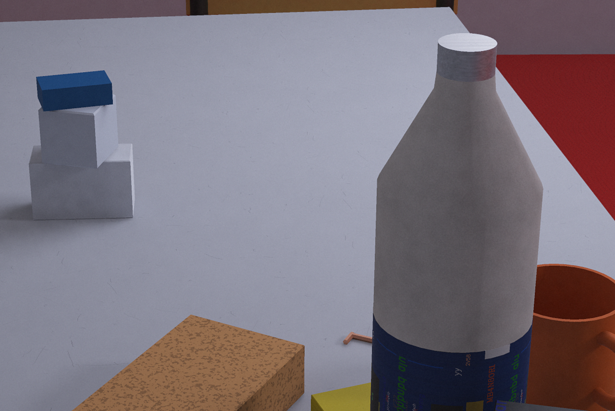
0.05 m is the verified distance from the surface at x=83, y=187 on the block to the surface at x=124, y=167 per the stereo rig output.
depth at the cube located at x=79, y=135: 1.486 m.
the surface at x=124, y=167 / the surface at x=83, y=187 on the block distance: 0.05 m.
